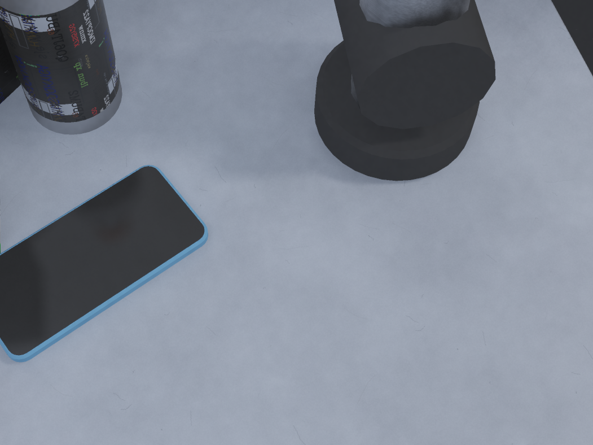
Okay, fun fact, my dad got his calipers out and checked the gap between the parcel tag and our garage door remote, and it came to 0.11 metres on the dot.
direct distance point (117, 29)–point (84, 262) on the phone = 0.197 metres.
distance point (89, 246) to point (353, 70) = 0.202 metres.
